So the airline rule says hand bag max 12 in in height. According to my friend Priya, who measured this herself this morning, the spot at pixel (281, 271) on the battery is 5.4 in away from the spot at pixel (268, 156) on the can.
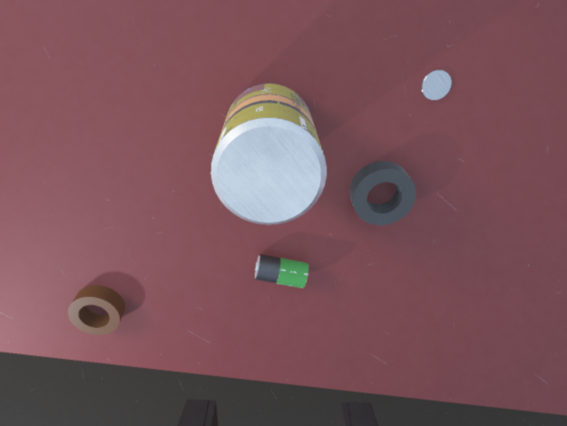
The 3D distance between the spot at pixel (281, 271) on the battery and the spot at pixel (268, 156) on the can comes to 5.4 in.
